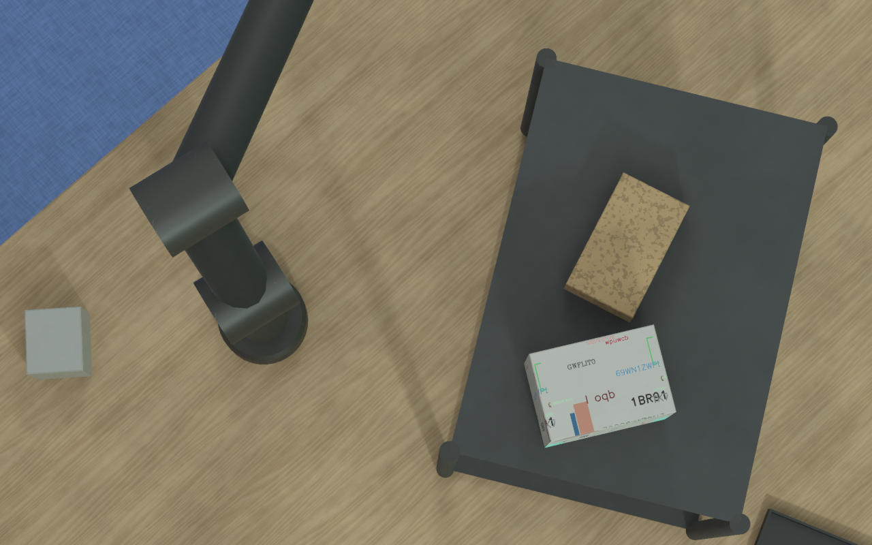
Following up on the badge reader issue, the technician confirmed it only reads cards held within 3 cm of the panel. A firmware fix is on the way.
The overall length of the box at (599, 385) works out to 11 cm.
